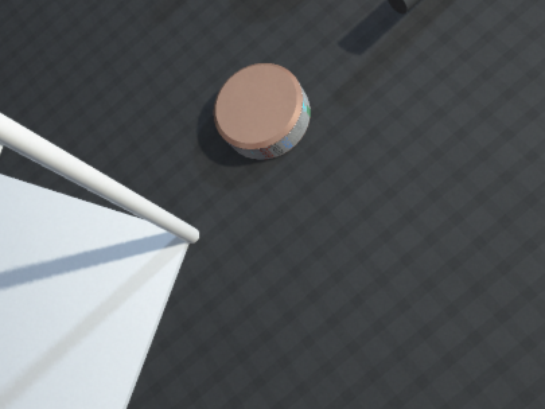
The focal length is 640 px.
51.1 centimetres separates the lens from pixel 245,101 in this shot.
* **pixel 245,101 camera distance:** 51.1 centimetres
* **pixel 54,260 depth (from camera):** 55.6 centimetres
